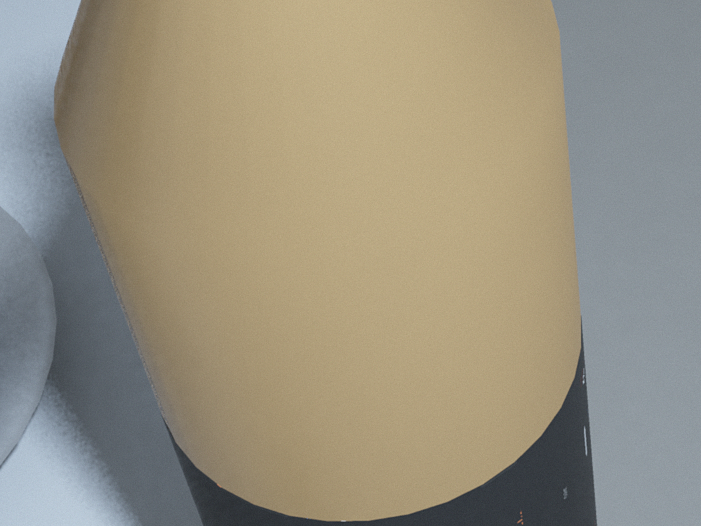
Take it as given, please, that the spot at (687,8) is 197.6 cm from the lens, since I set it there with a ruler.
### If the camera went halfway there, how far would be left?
98.8 cm.

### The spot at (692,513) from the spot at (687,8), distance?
65 cm.

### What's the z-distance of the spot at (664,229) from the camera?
177.5 cm.

